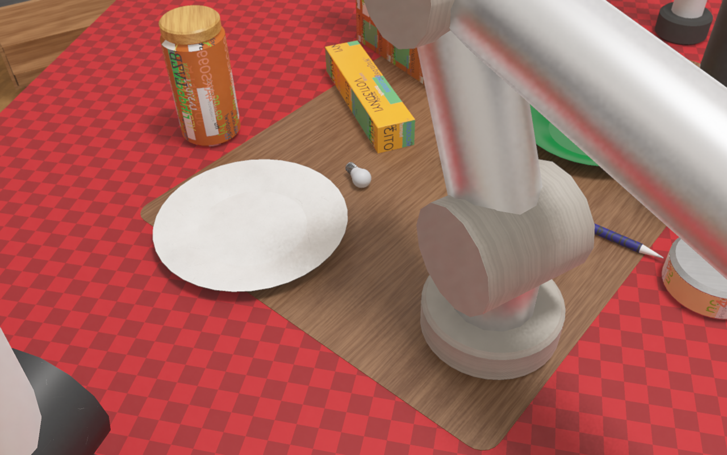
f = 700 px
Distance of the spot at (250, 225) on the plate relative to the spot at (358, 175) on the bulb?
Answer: ~5 inches
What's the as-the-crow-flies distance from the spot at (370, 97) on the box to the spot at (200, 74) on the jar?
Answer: Looks like 7.8 inches.
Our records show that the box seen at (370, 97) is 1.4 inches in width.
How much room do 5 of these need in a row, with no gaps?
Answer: That would be 7 inches.
